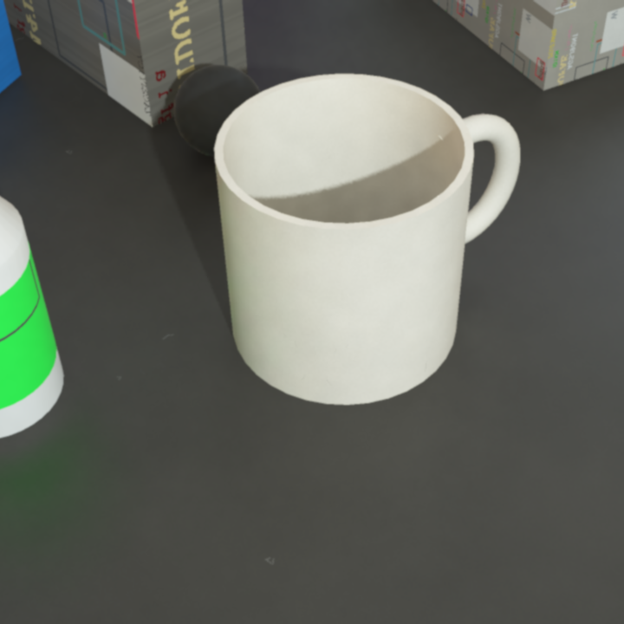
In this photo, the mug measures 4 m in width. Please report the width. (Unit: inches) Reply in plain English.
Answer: About 4 inches, going by the photo. Is 4 m a typo?
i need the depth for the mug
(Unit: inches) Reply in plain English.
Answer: 15 inches or so.
